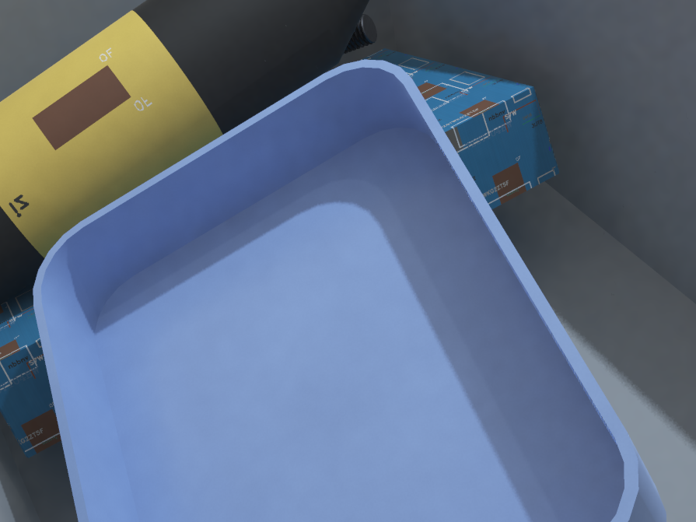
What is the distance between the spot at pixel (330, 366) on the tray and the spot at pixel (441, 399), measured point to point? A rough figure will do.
0.06 m.
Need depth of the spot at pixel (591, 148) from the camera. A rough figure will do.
0.69 m.
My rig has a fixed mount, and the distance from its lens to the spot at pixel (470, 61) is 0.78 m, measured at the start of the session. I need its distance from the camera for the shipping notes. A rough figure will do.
0.78 m.
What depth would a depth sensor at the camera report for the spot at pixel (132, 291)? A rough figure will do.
0.58 m.
